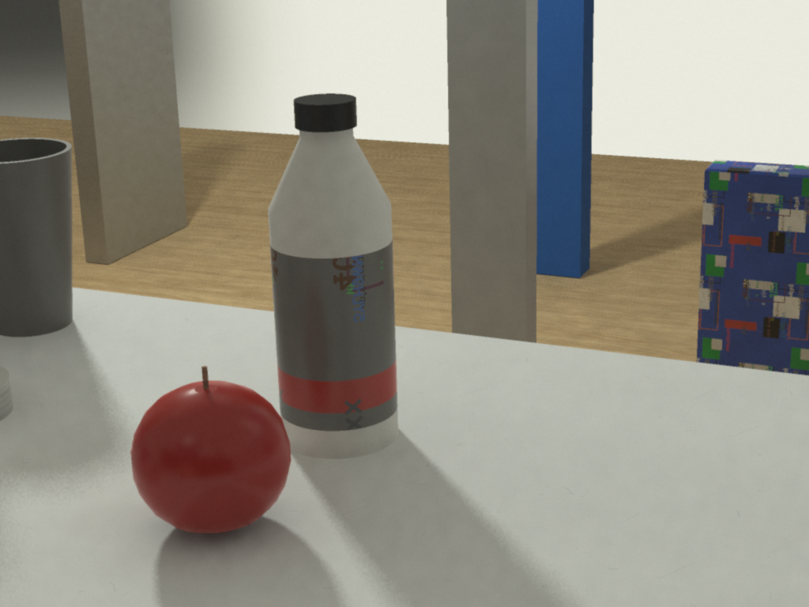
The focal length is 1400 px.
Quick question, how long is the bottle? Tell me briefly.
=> I make the bottle about 7 inches.
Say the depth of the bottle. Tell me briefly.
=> Looks like 26.2 inches.
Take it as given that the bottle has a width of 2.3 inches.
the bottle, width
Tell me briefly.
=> 2.3 inches
